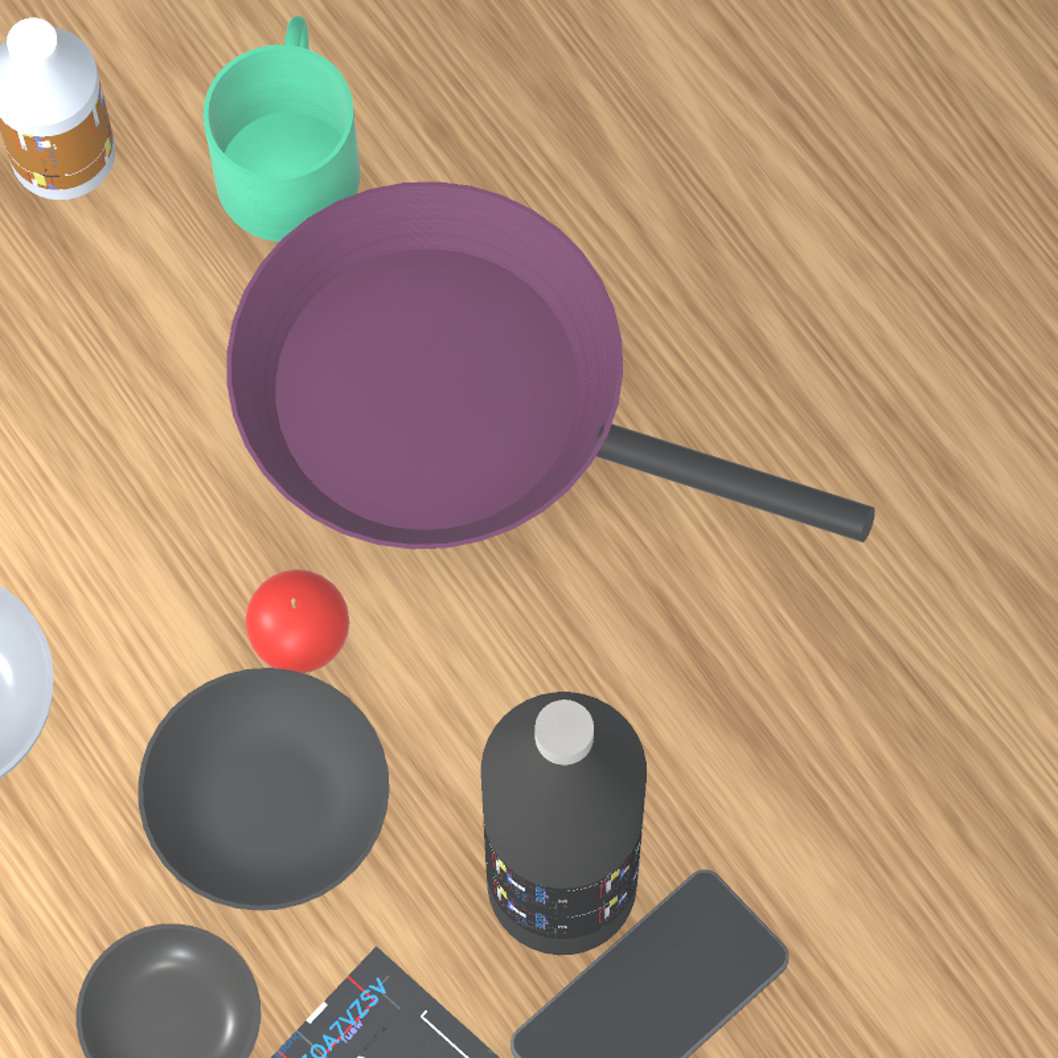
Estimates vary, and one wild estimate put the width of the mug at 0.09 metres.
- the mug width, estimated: 0.1 metres.
